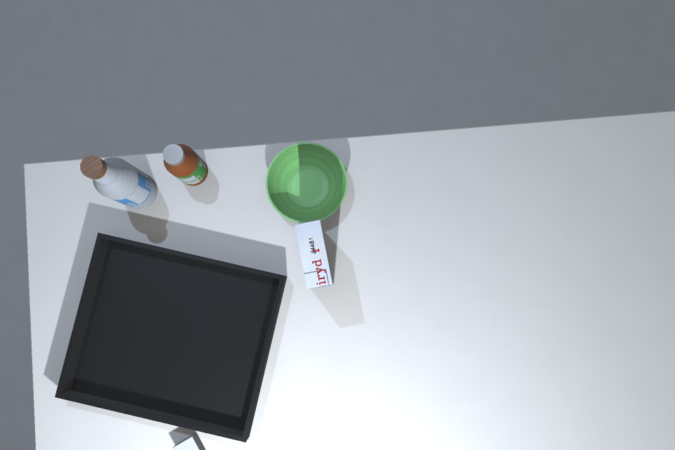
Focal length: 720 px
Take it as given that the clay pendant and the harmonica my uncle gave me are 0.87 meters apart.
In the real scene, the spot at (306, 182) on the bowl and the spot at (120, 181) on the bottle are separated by 0.302 meters, point to point.
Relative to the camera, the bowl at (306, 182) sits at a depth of 1.181 meters.
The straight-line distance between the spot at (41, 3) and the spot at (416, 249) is 1.571 meters.
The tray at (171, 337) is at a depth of 1.158 meters.
